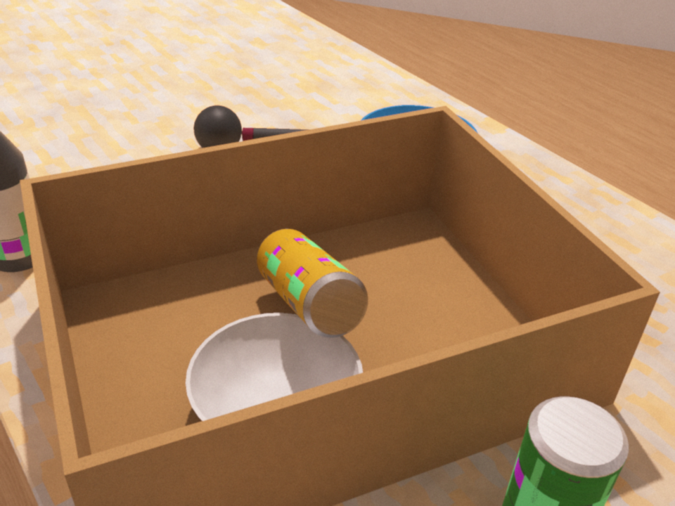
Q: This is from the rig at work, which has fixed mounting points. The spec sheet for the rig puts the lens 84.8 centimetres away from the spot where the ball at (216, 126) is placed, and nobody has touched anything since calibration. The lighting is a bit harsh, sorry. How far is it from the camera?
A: You said it's 84.8 centimetres.
